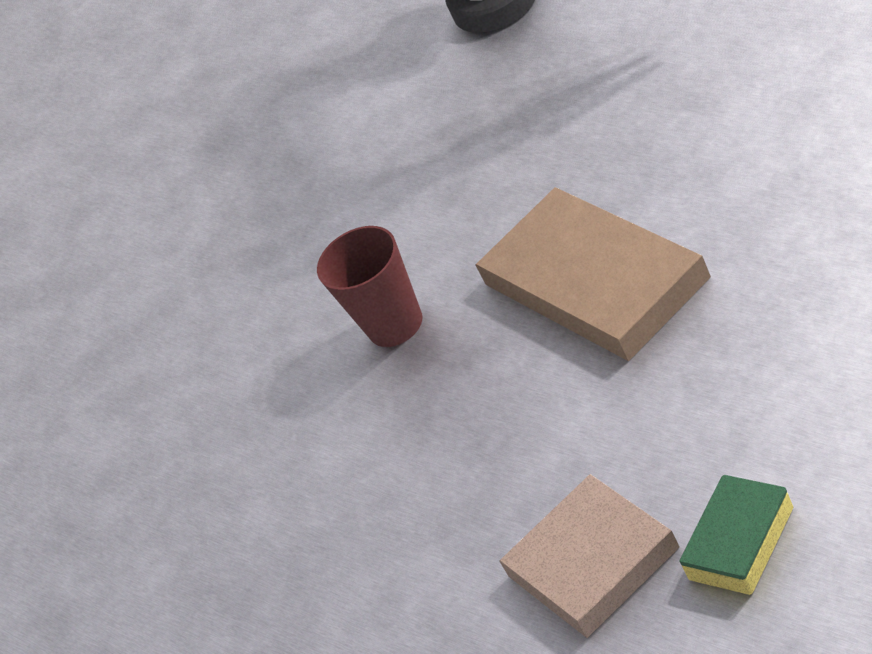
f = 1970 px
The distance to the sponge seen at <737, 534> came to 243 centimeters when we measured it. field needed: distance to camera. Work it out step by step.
Distance from the camera ≈ 243.0 cm (as stated)
No estimate is needed, so the answer is 243.0 cm.
